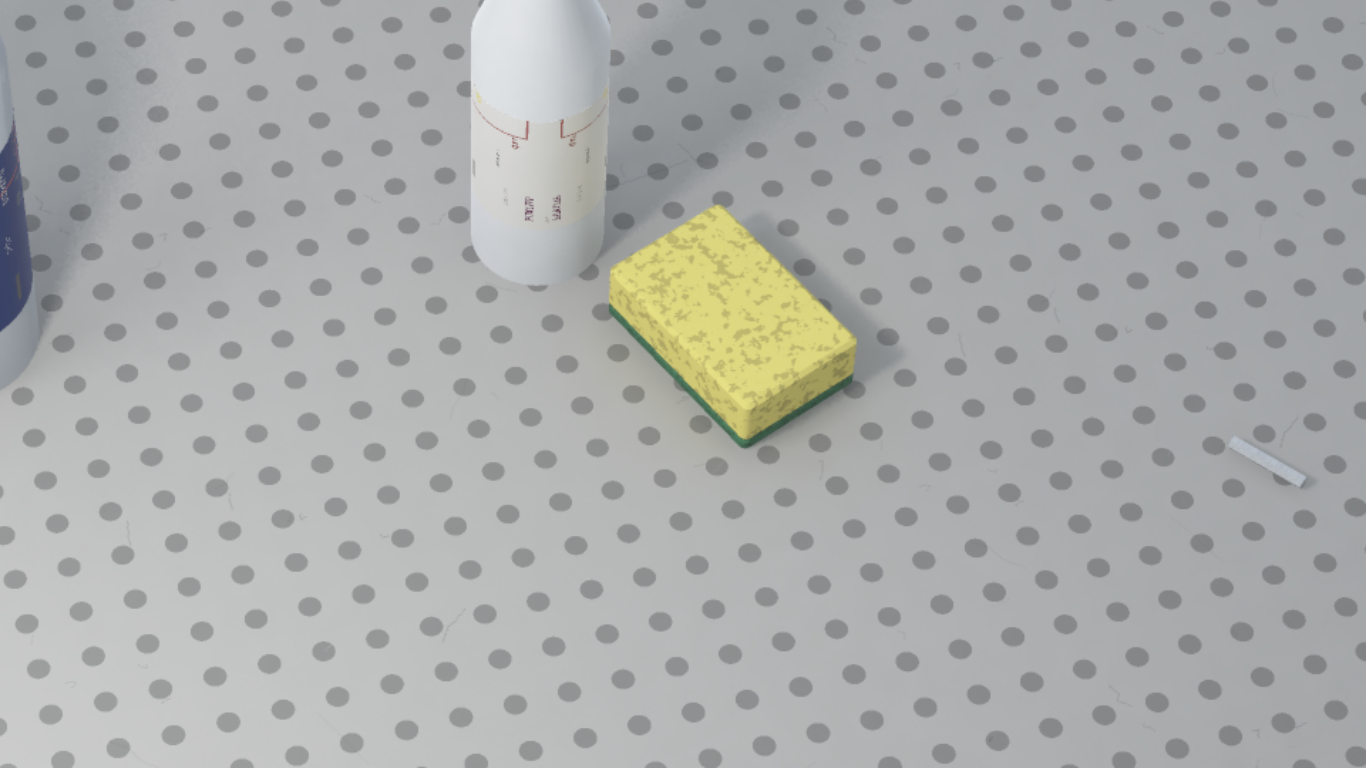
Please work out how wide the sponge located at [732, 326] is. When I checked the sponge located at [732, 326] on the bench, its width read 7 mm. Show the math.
7 mm can't be right, so I'll go by the picture.
Distance from the camera: about 206.8 cm
Endpoints: (676, 379), (787, 271)
Apparent size = sqrt((787 - 676)^2 + (379 - 271)^2) = 155 px
Focal length: about 4710 px
Actual size = distance from the camera * apparent size / focal length = 206.8 * 155 / 4710 = 6.8 cm
